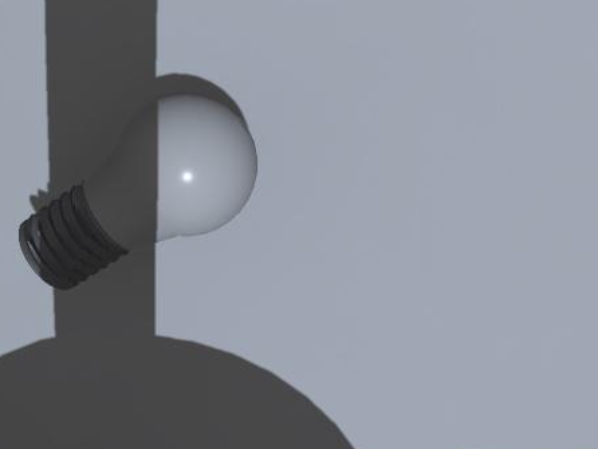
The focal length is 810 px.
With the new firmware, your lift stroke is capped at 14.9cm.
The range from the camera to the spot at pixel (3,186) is 12cm.
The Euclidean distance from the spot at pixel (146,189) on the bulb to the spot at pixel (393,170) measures 3.6cm.
